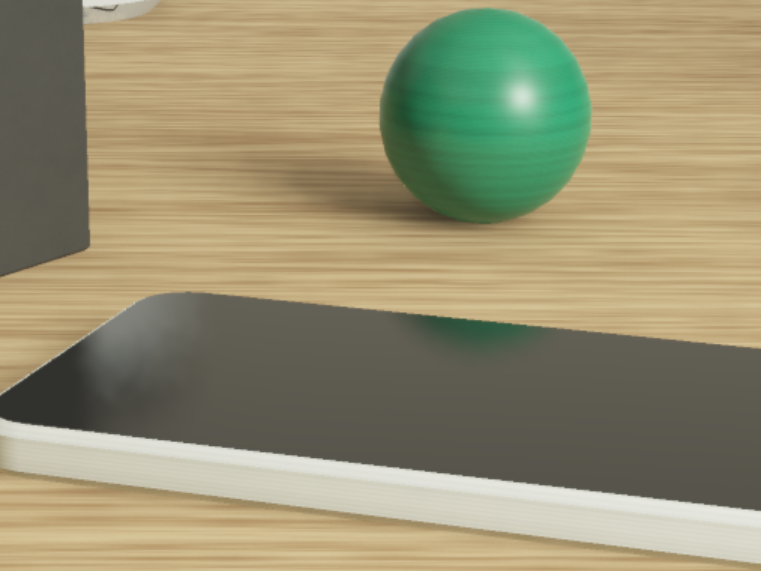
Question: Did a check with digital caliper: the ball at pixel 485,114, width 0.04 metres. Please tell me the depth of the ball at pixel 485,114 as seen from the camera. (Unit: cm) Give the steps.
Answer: Actual size = 4.0 cm, as given
Edge pixels: (380, 115), (590, 115)
Size in the image = 590 - 380 = 210 px
Focal length ≈ 2350 px
Distance from the camera = focal length × actual size / size in the image = 2350 × 4.0 / 210 = 44.8 cm
